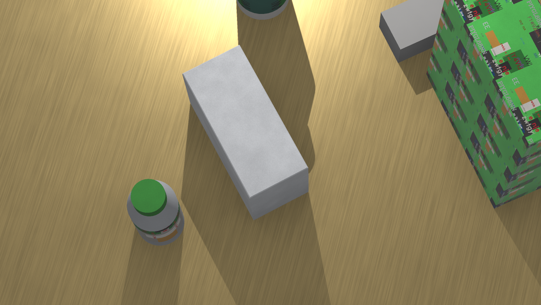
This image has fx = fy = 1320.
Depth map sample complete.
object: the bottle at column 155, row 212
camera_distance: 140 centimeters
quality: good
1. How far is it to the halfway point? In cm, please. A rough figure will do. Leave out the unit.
70
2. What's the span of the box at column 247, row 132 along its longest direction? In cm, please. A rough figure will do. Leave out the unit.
18
